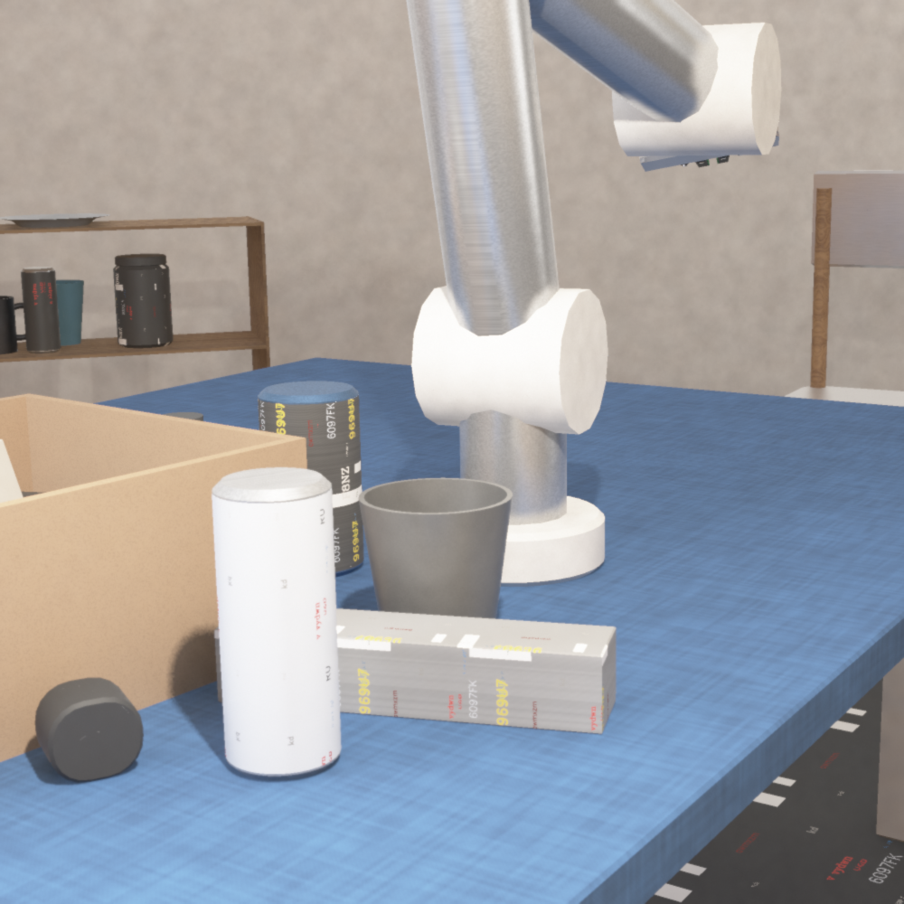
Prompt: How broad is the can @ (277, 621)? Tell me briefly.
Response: The width across the can @ (277, 621) works out to 2 in.

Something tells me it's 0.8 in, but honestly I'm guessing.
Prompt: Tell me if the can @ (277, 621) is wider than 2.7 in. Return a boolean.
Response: False

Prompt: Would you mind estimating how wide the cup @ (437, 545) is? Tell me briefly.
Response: For the cup @ (437, 545), the width is 2.9 in.

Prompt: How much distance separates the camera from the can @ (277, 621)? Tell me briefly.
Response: The distance from the camera to the can @ (277, 621) is 25.6 in.

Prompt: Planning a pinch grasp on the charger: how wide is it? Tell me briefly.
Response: The width across the charger works out to 1.8 in.

